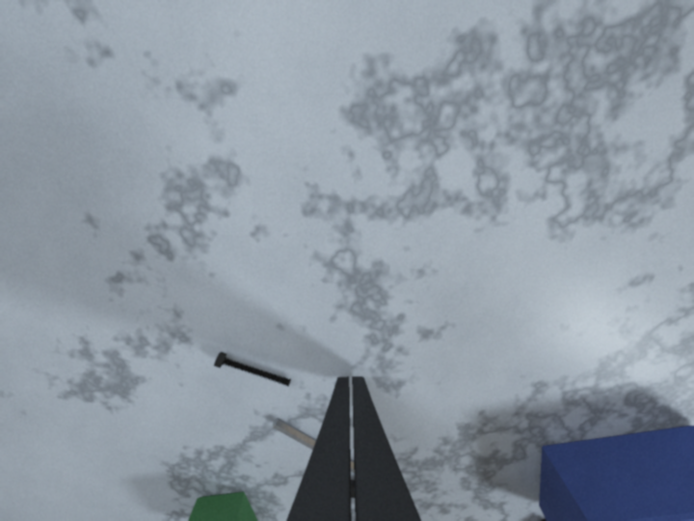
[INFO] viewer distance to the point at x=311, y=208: 91 millimeters
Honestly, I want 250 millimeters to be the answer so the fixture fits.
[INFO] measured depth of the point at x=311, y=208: 91 millimeters
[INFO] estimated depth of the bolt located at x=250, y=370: 109 millimeters
